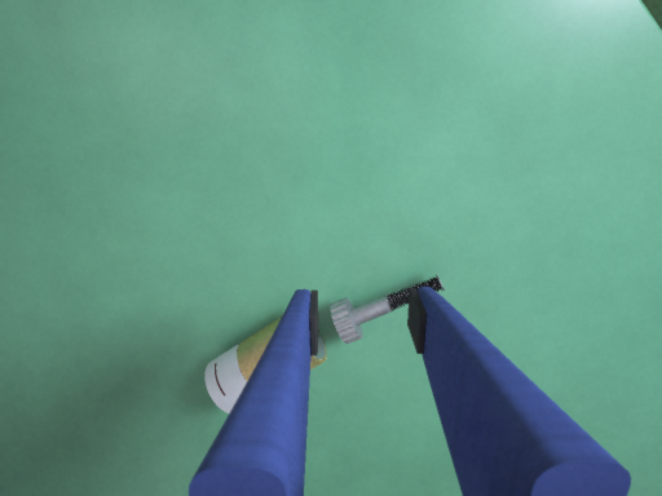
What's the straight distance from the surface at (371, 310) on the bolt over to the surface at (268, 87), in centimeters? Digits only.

12.4

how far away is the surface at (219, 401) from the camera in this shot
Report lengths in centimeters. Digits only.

22.1

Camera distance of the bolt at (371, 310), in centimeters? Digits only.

21.9

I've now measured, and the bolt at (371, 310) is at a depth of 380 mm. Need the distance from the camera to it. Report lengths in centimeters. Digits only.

38

